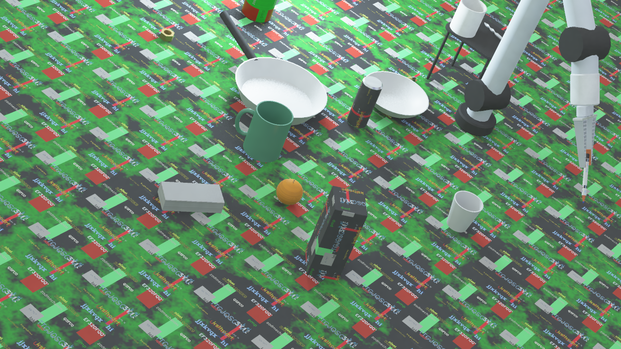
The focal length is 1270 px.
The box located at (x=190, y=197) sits 2.77m from the camera.
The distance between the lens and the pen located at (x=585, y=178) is 3.05m.
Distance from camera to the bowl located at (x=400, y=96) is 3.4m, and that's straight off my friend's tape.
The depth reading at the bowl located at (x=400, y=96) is 3.4m.
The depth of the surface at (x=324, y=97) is 3.23m.
